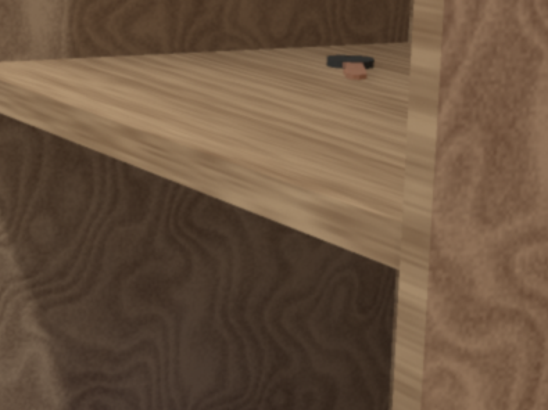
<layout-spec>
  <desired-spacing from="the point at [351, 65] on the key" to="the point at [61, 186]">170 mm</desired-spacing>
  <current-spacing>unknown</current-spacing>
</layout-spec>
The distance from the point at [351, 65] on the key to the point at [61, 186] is 128 mm.
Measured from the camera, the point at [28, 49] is 741 mm away.
